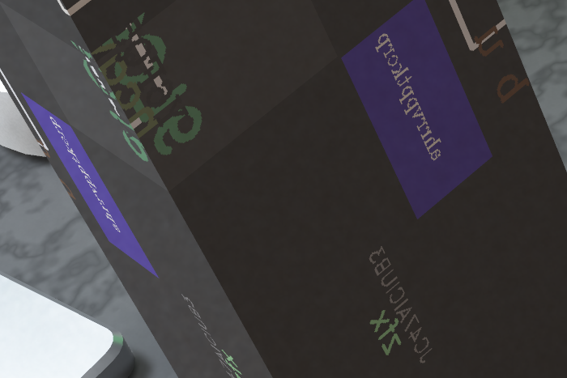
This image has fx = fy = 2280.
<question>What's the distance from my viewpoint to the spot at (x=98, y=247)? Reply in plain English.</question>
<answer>Relative to the camera, the spot at (x=98, y=247) sits at a depth of 66.6 centimeters.</answer>
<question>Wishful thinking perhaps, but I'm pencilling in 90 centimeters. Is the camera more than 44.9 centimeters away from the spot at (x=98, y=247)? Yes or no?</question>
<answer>yes</answer>
